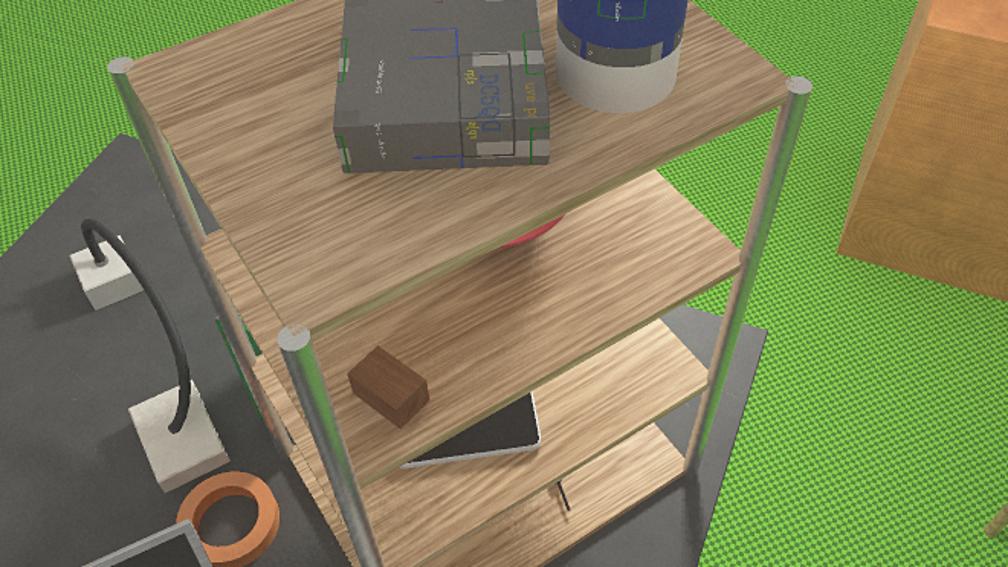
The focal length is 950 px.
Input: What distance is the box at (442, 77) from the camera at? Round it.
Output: Somewhere near 0.63 m.
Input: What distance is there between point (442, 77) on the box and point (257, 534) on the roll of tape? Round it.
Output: The distance is about 0.67 m.
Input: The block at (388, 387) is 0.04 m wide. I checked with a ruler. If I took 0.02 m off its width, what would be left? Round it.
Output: That would be 0.02 m.
